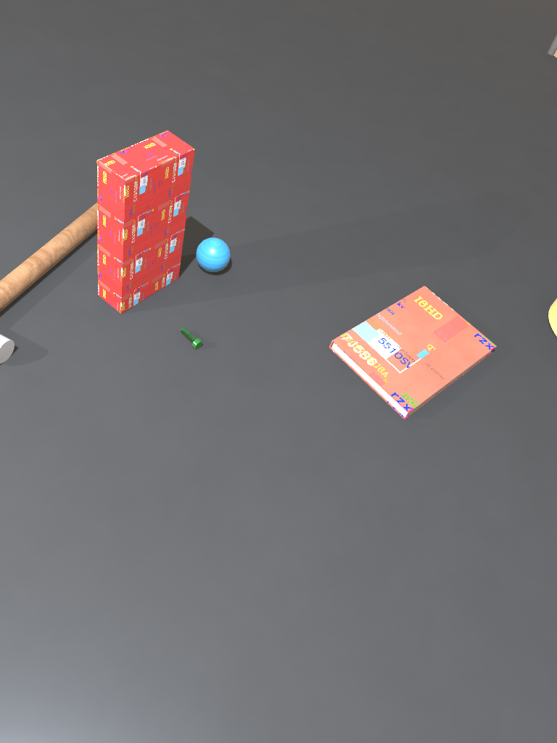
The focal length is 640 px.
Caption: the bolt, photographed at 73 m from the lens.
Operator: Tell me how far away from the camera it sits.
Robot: 73 m can't be right. It looks like about 73.4 centimeters.
